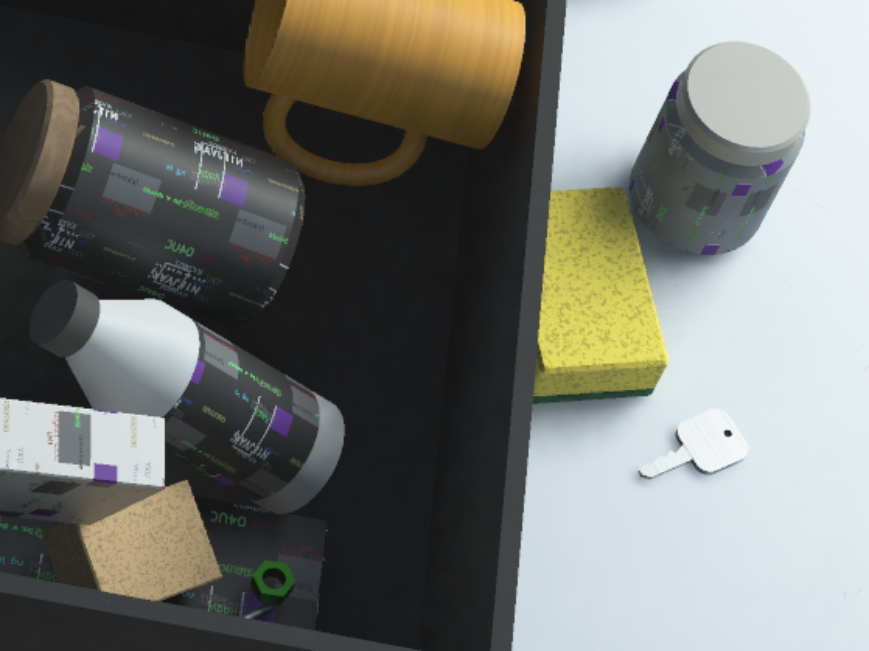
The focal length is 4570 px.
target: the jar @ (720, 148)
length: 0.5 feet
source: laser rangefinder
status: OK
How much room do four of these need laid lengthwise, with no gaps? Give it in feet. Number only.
2
